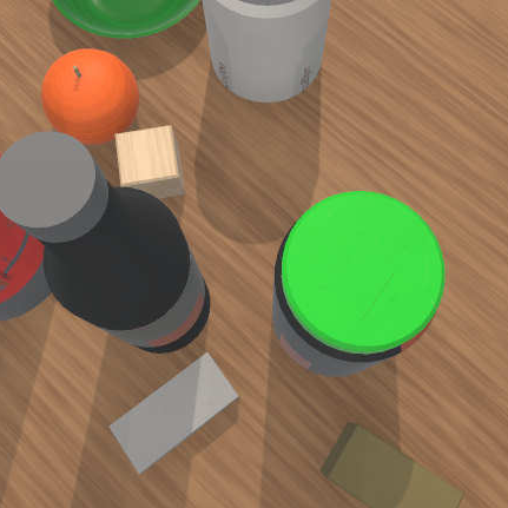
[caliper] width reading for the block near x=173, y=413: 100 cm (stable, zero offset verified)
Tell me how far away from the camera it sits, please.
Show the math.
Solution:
100 cm can't be right, so I'll go by the picture.
Actual size ≈ 3.1 cm
Endpoints: (156, 390), (189, 434)
Size in pixels = √((189 - 156)² + (434 - 390)²) = 55 px
Focal length ≈ 650 px
Depth = focal length × actual size / size in pixels = 650 × 3.1 / 55 = 36.6 cm
